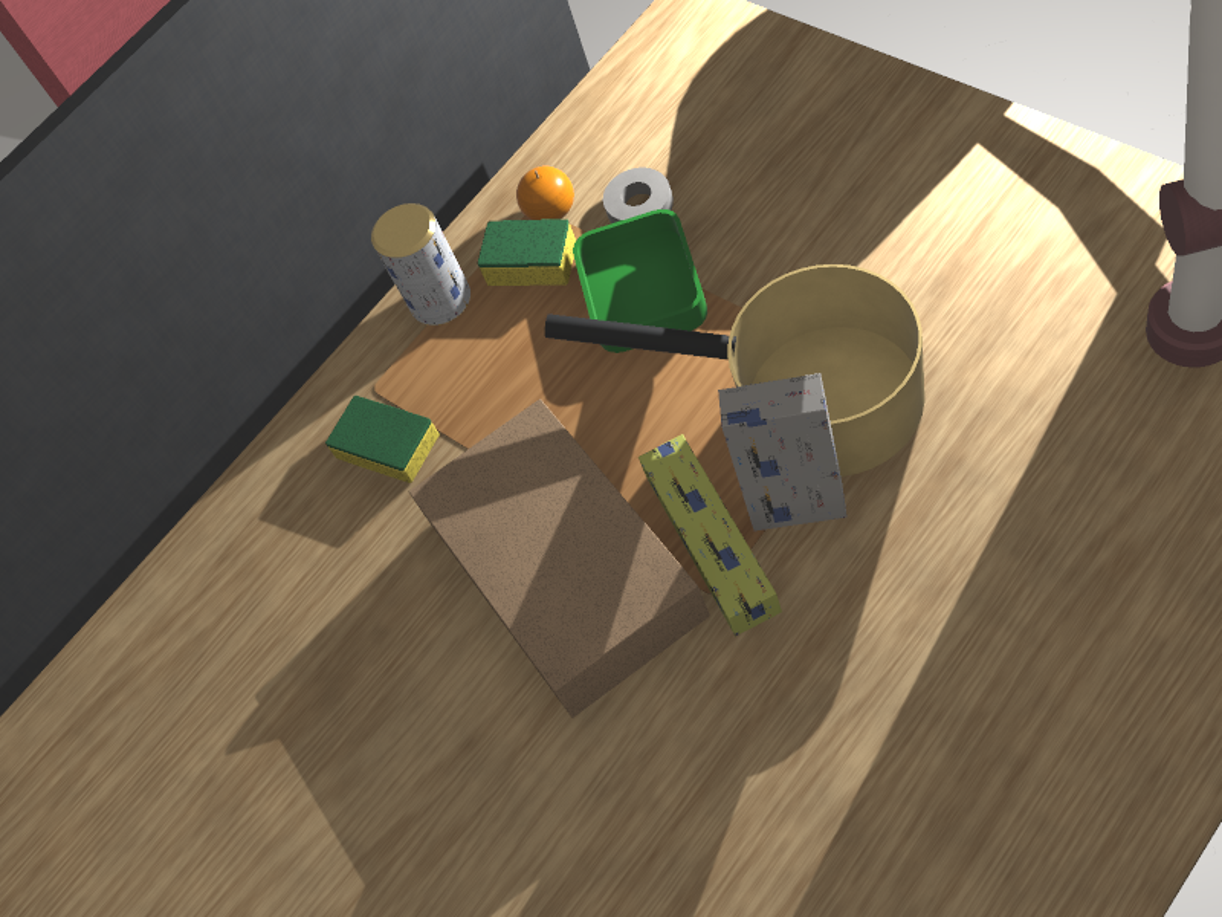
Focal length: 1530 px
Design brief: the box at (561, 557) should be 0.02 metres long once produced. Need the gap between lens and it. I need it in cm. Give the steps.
Real size ≈ 26.0 cm
Edge pixels: (480, 440), (643, 663)
Apparent size = √((643 - 480)² + (663 - 440)²) = 276 px
Depth = focal length × real size / apparent size = 1530 × 26.0 / 276 = 144.1 cm
